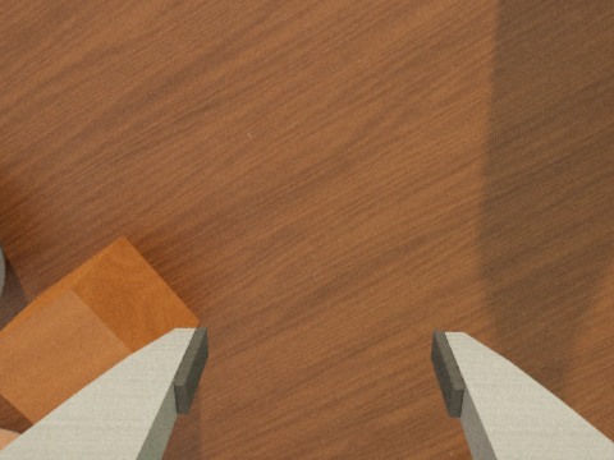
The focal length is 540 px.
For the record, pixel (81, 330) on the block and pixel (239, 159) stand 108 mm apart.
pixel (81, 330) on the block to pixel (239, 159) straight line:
108 mm
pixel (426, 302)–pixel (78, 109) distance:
206 mm
